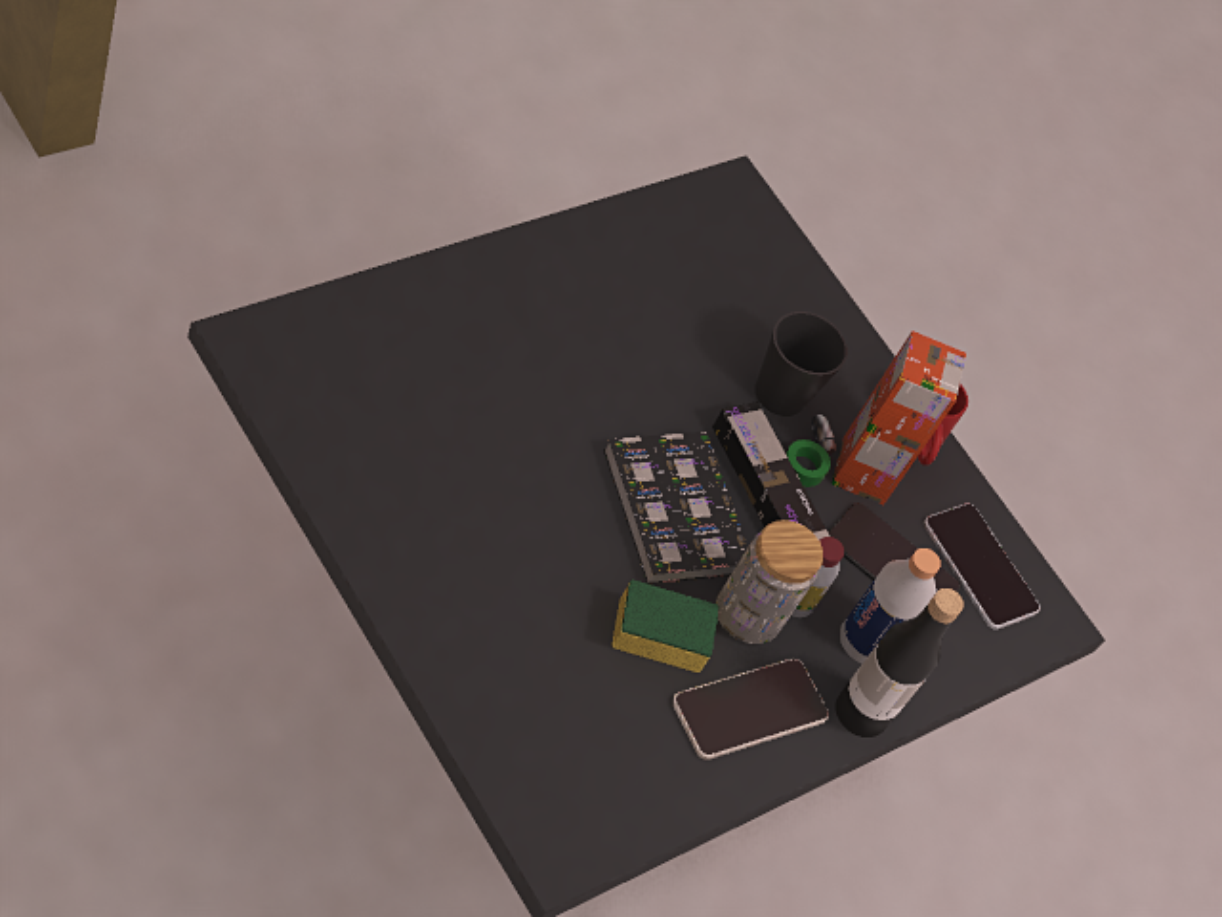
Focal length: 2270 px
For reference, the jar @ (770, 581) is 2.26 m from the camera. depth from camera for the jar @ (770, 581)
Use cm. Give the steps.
Distance from the camera = 226.0 cm (from the question)
So the depth is 226.0 cm.
